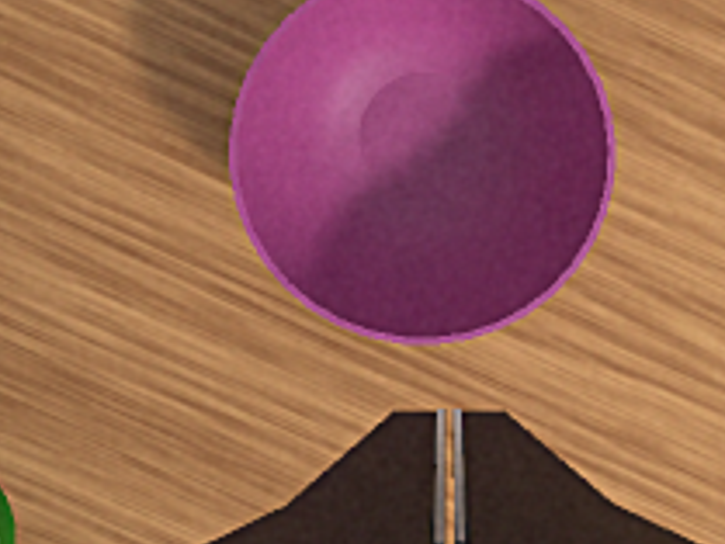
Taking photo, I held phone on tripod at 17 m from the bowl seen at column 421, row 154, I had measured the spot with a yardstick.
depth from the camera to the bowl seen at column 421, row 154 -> It looks closer to 16.6 inches, so I'd double-check that 17 m.
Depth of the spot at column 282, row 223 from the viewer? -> 15.7 inches
